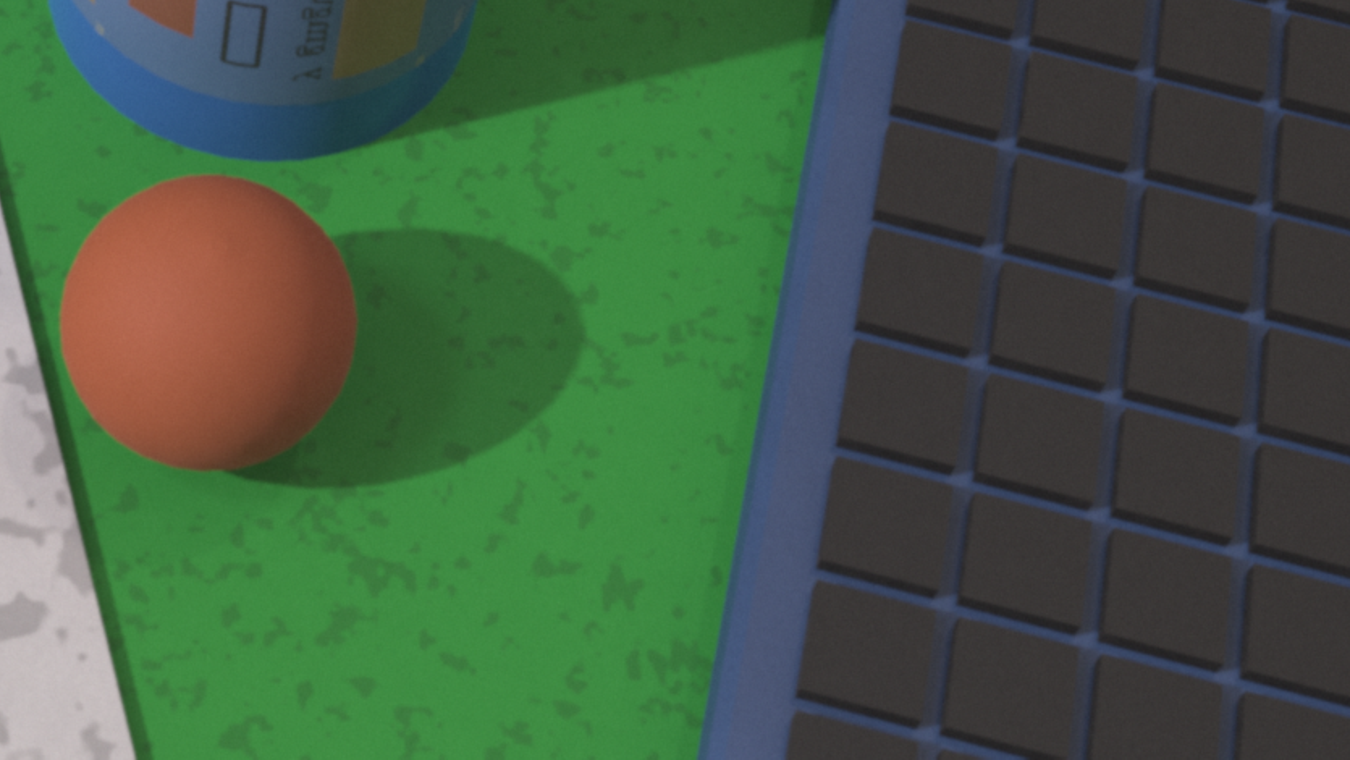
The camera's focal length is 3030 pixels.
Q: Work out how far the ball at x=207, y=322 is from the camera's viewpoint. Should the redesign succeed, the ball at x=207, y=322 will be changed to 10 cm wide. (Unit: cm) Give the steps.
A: True span: about 3.8 cm
Edge pixels: (64, 302), (353, 343)
Span in the image = sqrt((353 - 64)^2 + (343 - 302)^2) = 292 px
Distance from the camera = focal length * true span / span in the image = 3030 * 3.8 / 292 = 39.4 cm
